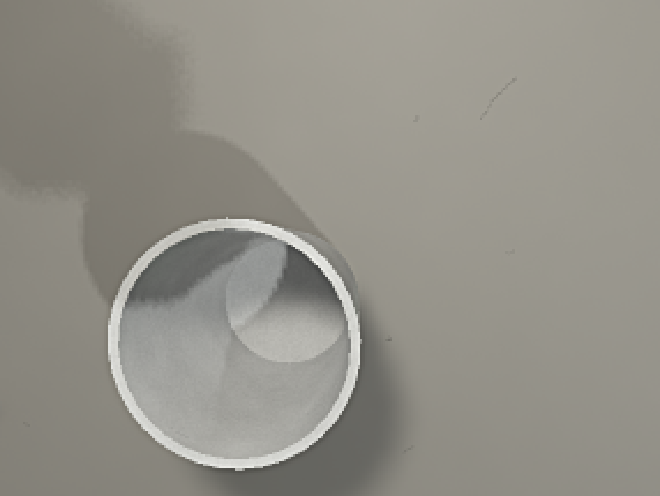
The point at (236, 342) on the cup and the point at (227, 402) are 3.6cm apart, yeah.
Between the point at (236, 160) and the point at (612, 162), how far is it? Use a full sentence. The vector from the point at (612, 162) to the point at (236, 160) has a length of 13.2cm.
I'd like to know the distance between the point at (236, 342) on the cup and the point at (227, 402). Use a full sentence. As the crow flies, the point at (236, 342) on the cup to the point at (227, 402) is 3.6cm.
